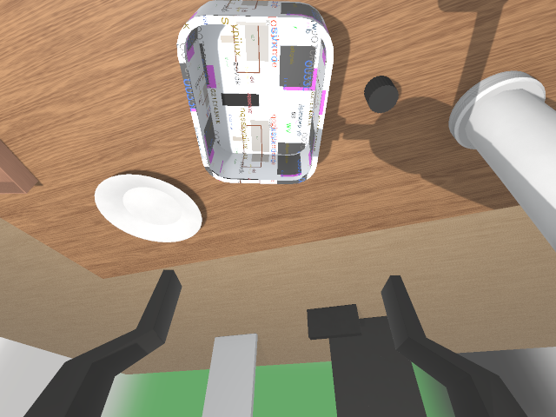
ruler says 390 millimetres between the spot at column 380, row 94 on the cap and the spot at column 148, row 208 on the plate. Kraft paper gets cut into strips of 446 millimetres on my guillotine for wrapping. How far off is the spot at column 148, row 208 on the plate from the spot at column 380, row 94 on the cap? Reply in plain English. You said it's 390 millimetres.
